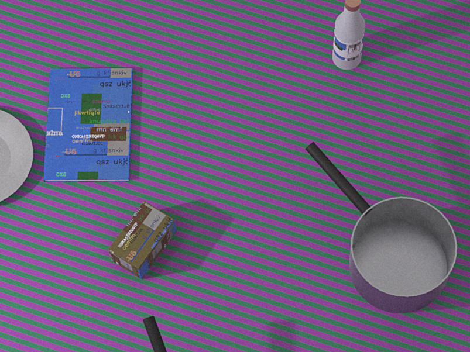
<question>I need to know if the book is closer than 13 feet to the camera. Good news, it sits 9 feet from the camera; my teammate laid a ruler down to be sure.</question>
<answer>yes</answer>
